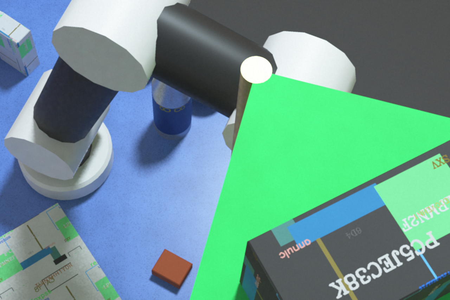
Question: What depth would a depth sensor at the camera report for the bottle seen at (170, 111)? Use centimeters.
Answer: 105.8 centimeters

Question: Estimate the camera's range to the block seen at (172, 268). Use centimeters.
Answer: 103.7 centimeters

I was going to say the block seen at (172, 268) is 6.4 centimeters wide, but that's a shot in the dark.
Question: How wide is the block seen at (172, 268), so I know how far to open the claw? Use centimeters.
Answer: 4 centimeters

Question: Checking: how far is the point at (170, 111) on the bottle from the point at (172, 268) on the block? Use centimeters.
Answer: 18.9 centimeters

